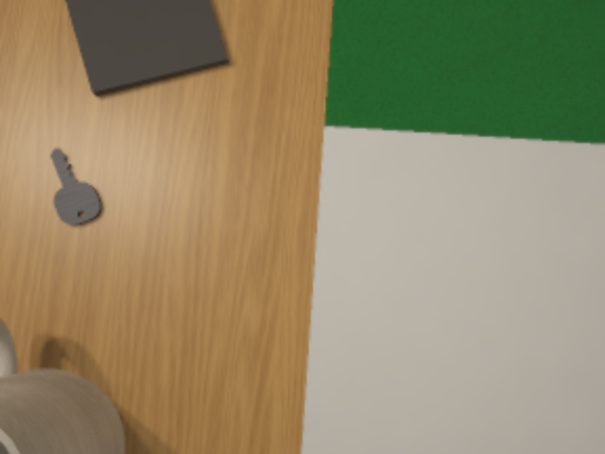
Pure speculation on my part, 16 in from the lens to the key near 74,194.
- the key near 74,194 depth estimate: 13 in
